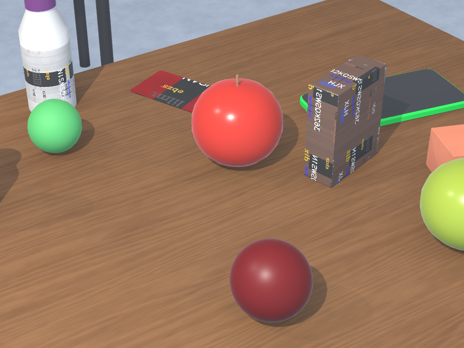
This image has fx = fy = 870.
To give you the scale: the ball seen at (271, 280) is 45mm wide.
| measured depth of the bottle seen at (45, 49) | 666mm |
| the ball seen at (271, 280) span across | 45mm |
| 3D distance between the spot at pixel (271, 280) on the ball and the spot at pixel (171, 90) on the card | 286mm |
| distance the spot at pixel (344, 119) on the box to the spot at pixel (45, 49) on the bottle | 233mm |
